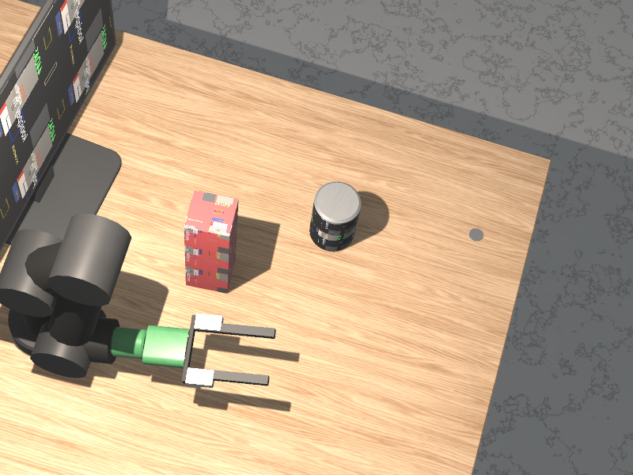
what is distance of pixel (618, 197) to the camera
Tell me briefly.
That's 3.22 meters.
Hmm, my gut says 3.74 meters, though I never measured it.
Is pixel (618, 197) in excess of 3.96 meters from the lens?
No
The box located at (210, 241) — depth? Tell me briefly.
Around 1.87 meters.
